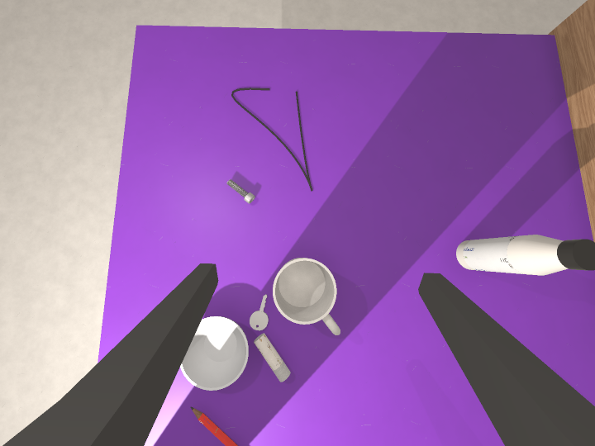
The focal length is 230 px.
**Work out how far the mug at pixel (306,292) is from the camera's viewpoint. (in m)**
0.339 m

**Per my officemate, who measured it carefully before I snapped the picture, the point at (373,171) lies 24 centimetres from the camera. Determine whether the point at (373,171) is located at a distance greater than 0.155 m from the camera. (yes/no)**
yes

